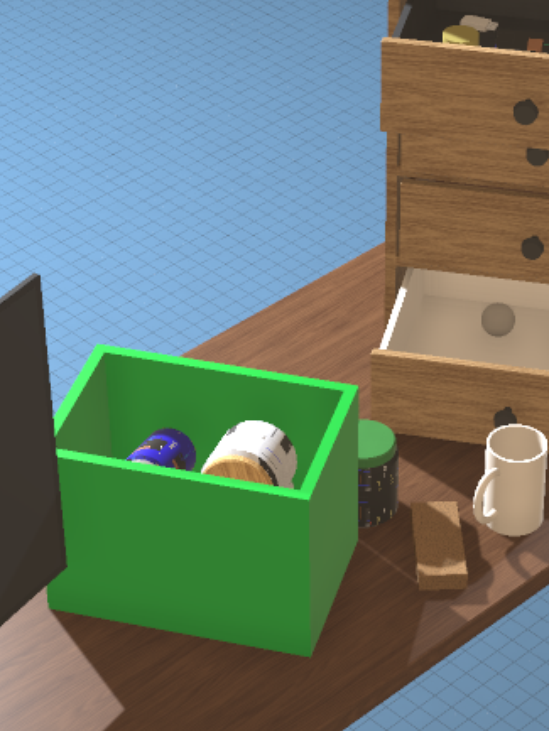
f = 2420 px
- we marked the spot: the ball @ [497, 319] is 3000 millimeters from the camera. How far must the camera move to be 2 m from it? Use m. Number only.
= 1
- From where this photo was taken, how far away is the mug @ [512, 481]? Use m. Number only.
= 2.7
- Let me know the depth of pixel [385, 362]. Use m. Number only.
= 2.82
